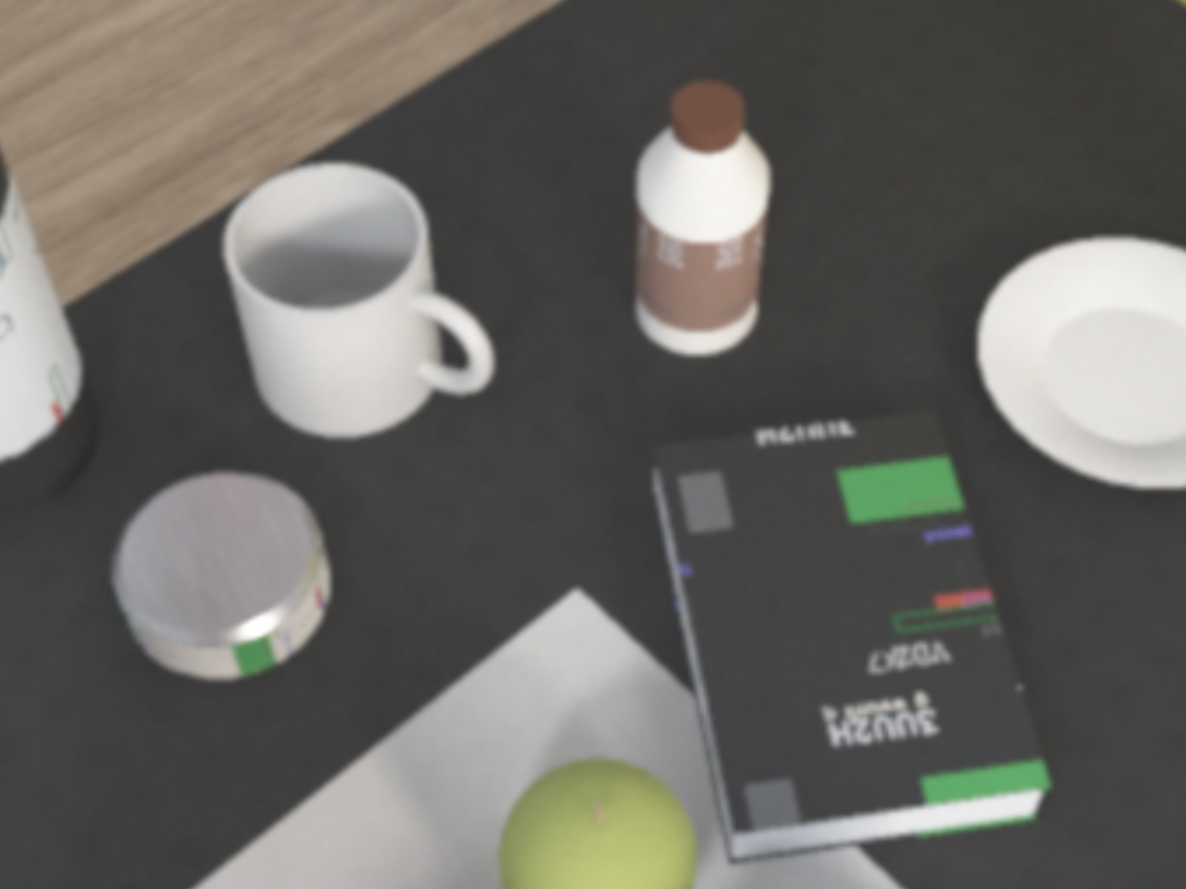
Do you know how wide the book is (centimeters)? 13
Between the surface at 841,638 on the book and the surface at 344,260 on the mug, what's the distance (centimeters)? 30
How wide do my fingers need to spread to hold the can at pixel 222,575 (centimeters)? 8
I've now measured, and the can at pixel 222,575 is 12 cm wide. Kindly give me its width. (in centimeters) 12
